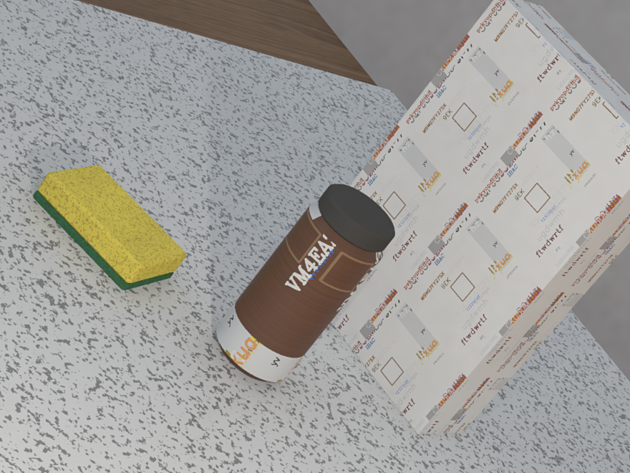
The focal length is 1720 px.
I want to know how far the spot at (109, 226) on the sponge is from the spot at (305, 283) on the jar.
146 mm.

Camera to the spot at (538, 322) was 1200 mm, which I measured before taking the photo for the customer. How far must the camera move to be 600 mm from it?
600 mm.

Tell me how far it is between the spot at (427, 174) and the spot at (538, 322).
132 mm.

